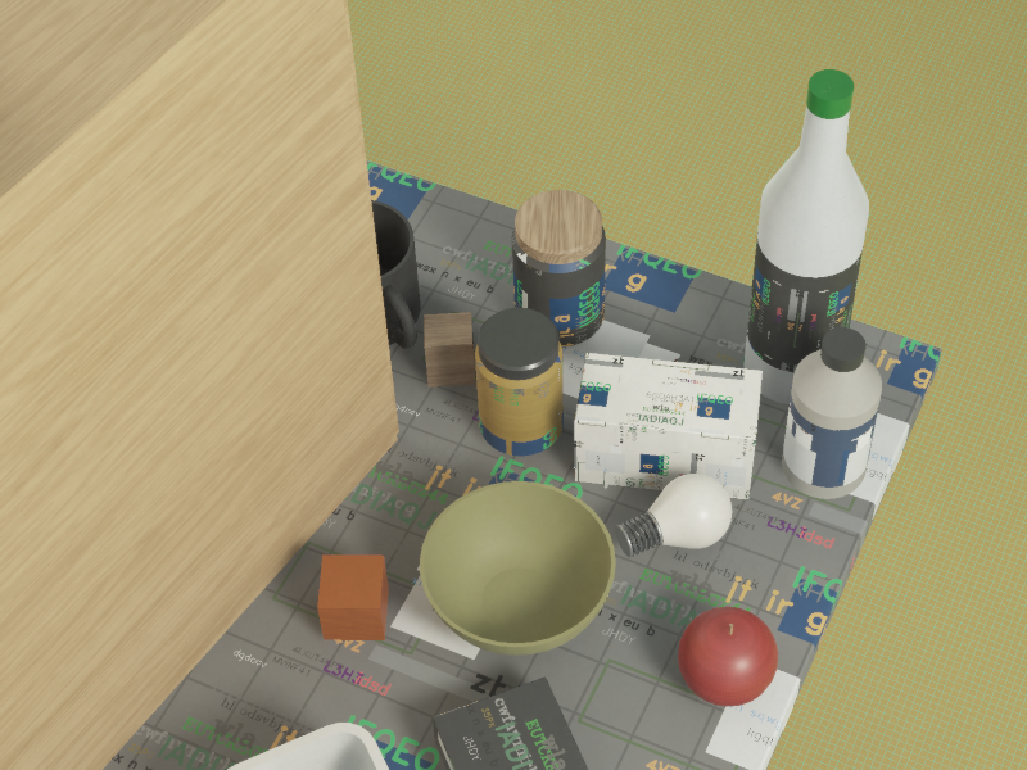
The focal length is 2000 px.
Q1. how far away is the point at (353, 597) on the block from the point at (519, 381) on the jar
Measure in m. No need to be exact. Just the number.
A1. 0.2

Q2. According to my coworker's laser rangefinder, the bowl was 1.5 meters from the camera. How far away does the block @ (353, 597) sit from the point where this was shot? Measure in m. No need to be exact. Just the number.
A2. 1.4

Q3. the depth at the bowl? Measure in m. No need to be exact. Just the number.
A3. 1.5

